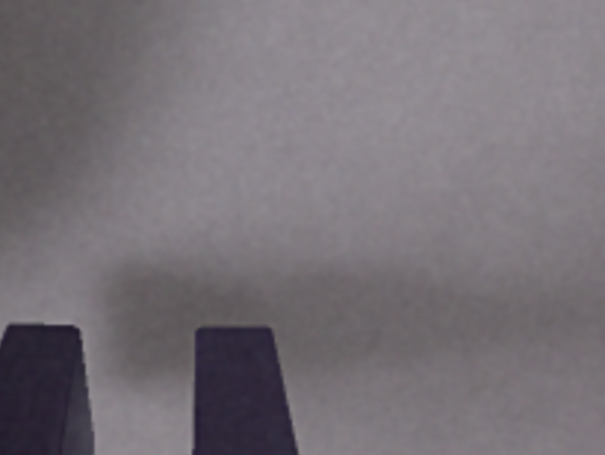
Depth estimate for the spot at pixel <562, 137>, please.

0.098 m

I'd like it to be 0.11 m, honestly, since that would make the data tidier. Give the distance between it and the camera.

0.098 m

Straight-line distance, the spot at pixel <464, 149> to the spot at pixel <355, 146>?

0.012 m

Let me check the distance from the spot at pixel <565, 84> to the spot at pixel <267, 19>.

0.034 m

